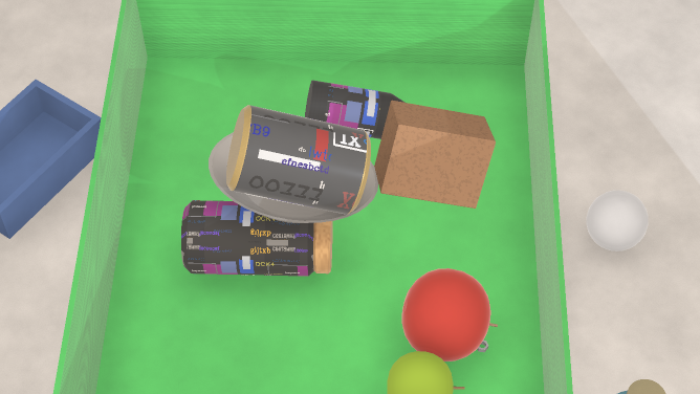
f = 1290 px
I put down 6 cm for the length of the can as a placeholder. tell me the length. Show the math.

Depth ≈ 108.4 cm
Edge pixels: (230, 145), (367, 176)
Span in pixels = √((367 − 230)² + (176 − 145)²) = 140 px
Physical span = depth × span in pixels / focal length = 108.4 × 140 / 1290 = 11.8 cm
